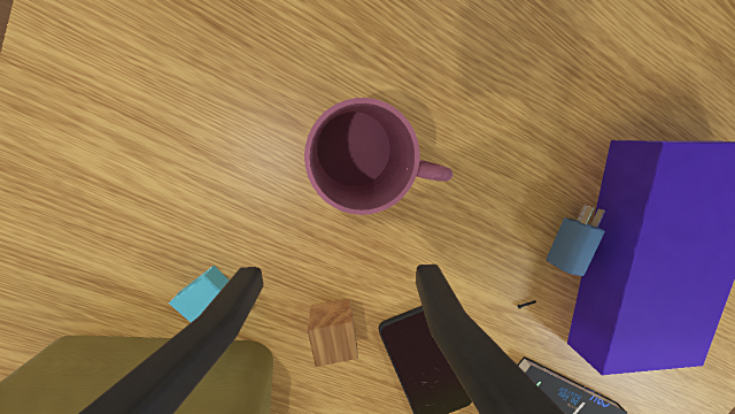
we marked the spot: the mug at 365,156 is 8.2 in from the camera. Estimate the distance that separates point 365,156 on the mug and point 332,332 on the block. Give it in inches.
Approximately 5.1 in
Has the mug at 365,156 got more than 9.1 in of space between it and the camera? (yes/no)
No
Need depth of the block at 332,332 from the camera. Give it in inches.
Approximately 8.2 in
